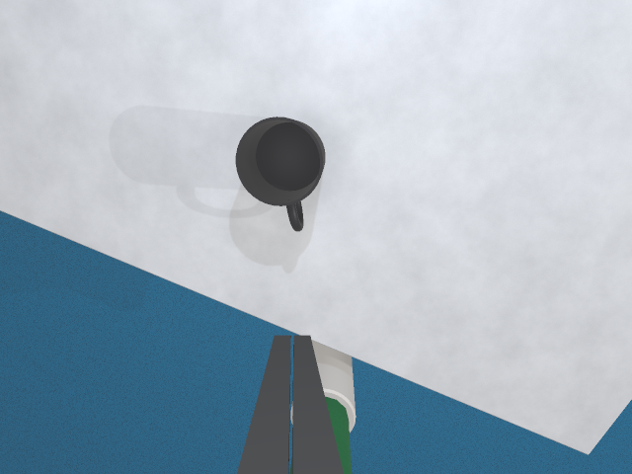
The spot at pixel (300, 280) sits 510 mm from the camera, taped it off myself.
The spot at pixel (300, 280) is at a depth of 510 mm.
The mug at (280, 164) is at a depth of 469 mm.
